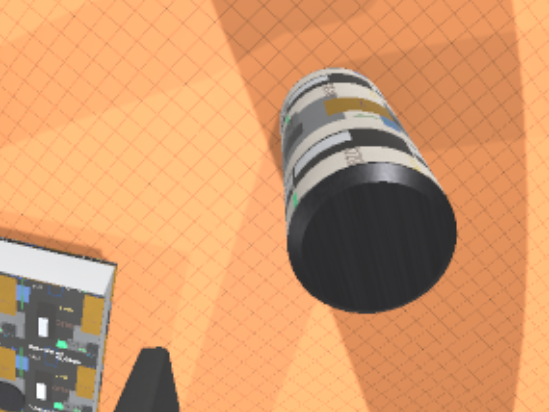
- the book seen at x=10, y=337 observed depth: 31.5cm
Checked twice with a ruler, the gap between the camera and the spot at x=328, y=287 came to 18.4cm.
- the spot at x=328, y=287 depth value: 18.4cm
